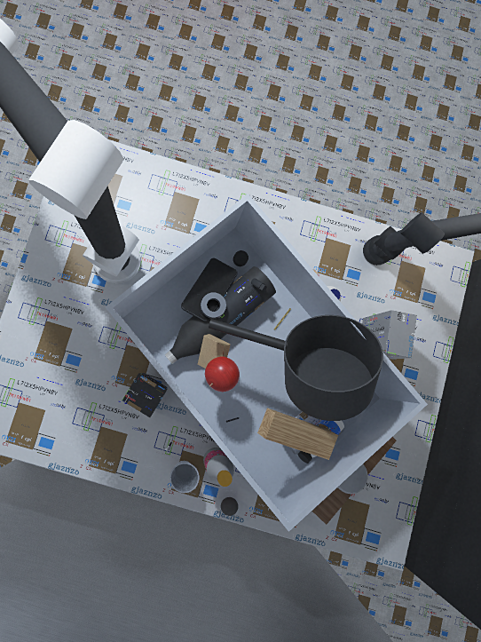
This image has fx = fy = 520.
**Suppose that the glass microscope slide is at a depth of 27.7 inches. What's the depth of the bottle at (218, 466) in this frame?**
44.1 inches

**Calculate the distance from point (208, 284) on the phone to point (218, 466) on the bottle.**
16.7 inches

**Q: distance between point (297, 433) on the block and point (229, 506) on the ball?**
11.3 inches

